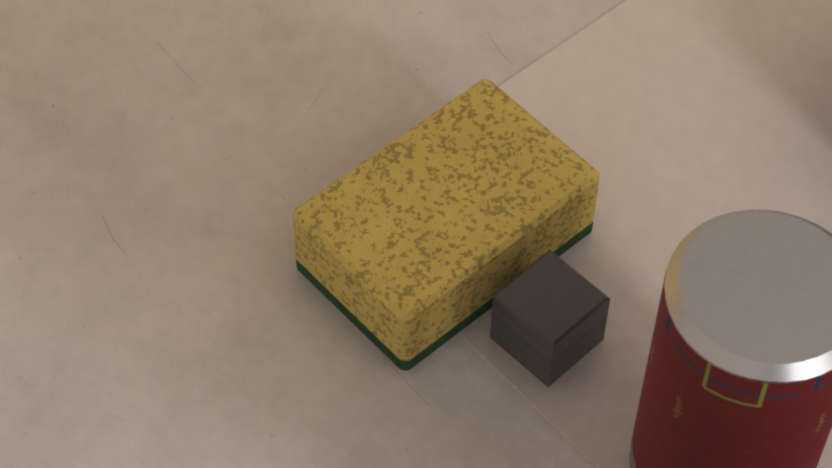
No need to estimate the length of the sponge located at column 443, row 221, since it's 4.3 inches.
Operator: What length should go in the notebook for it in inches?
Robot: 4.3 inches
